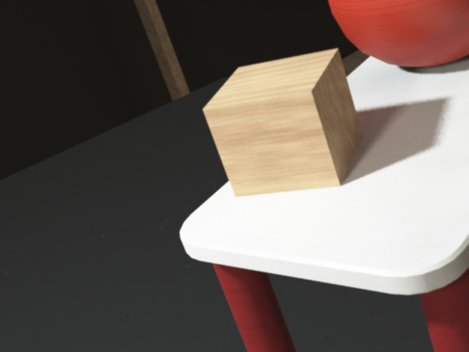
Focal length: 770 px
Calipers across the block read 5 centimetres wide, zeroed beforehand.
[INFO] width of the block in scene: 5 centimetres
